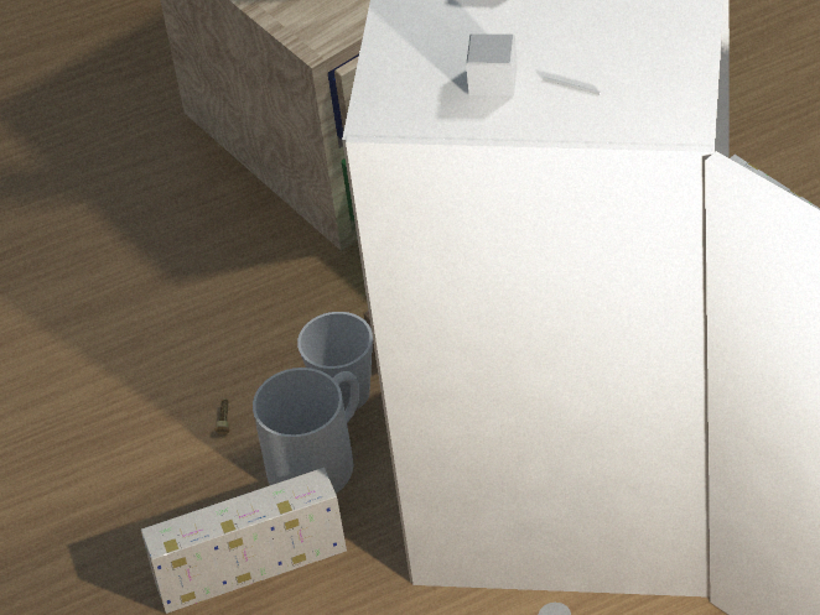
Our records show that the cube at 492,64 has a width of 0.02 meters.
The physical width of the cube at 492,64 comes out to 0.02 meters.
